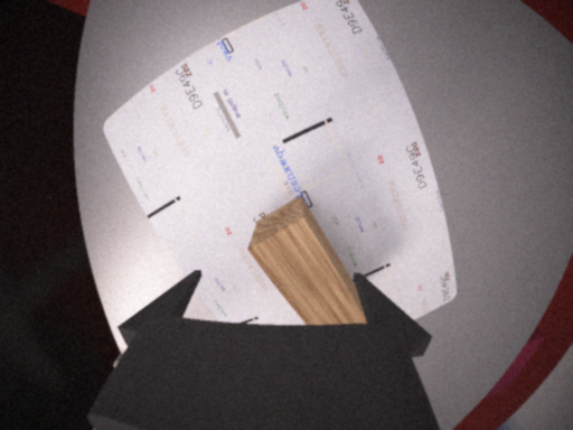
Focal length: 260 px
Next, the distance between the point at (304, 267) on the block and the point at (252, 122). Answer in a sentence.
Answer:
It comes to 5.5 inches.
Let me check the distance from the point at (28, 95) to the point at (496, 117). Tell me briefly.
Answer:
~28.2 inches
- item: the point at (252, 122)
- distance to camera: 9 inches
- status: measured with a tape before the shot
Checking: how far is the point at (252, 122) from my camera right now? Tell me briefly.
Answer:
9 inches, as you mentioned.
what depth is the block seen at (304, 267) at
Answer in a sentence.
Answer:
It's 7.9 inches away.
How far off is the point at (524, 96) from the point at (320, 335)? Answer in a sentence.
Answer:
I get 14.5 inches.
